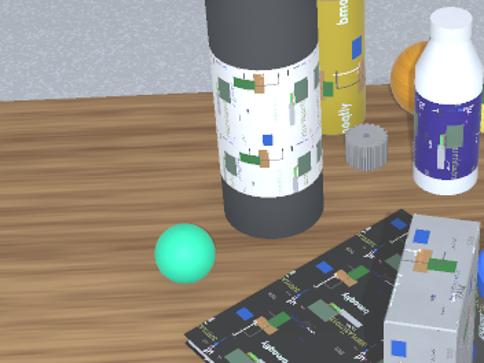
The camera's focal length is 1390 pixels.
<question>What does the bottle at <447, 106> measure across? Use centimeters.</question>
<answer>5 cm</answer>
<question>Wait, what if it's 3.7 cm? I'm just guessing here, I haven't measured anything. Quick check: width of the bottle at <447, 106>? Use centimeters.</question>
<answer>5 cm</answer>
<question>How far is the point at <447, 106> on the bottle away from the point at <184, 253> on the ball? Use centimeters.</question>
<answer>21.9 cm</answer>
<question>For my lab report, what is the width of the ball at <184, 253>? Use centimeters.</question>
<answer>4.2 cm</answer>
